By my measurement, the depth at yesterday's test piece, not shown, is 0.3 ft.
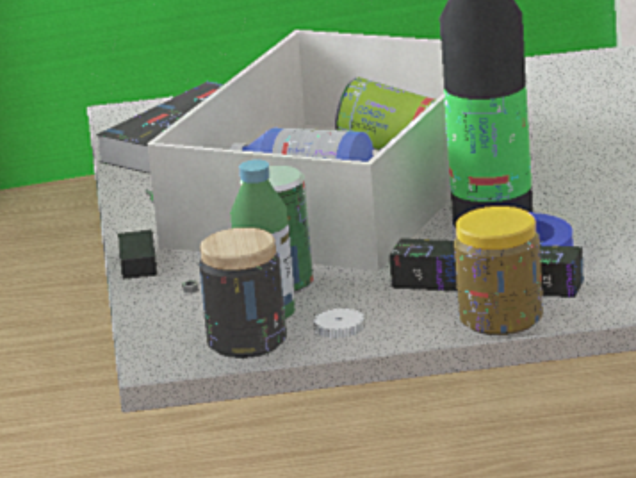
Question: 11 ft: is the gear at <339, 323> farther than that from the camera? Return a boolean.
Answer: False

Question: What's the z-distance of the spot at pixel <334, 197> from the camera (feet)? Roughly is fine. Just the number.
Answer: 9

